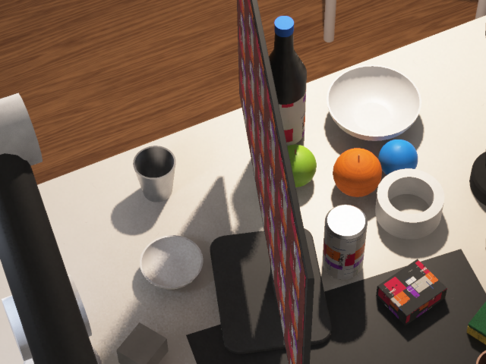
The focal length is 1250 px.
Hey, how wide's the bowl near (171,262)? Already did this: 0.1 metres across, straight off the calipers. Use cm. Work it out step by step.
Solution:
Physical size = 10.0 cm (your figure)
Answer: 10.0 cm
